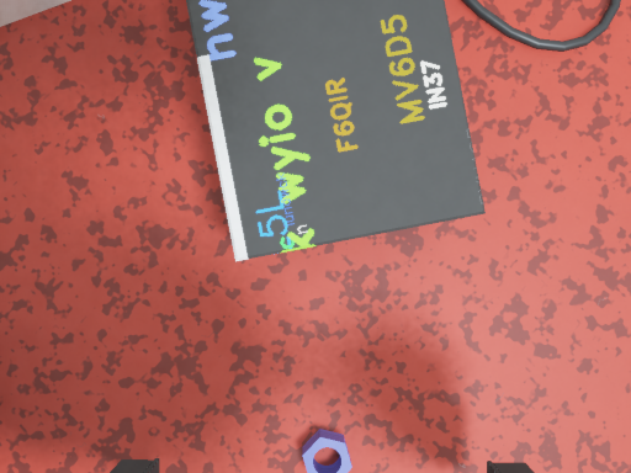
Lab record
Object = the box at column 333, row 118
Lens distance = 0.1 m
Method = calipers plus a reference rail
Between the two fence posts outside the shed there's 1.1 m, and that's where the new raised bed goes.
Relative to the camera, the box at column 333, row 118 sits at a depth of 0.1 m.
